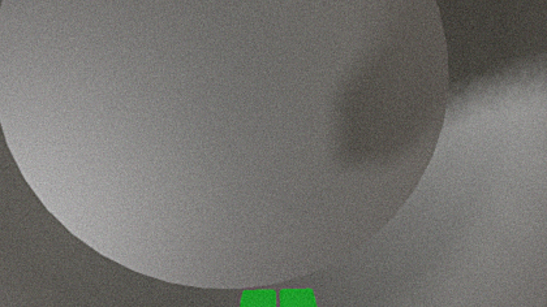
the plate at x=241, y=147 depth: 20.3 centimetres
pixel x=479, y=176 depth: 20.2 centimetres
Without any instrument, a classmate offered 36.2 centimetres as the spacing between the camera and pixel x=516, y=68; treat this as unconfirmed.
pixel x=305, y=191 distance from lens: 20.8 centimetres
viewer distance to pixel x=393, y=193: 20.9 centimetres
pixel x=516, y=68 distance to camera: 18.9 centimetres
